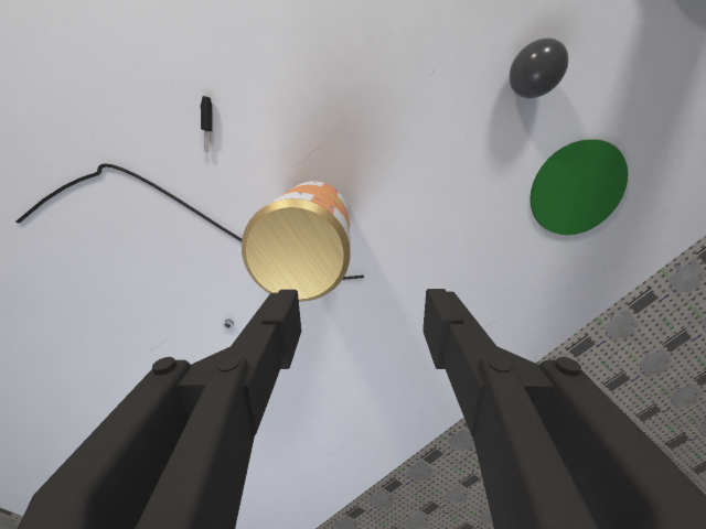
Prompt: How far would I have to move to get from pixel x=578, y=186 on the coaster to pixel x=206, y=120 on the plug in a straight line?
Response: My estimate is 34.5 centimeters.

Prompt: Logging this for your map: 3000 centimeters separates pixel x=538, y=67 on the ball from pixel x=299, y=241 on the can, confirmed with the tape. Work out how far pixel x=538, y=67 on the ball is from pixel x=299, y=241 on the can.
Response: 3000 centimeters can't be right. It looks like about 21.8 centimeters.

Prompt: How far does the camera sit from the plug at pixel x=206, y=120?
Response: The plug at pixel x=206, y=120 sits about 25 centimeters away.

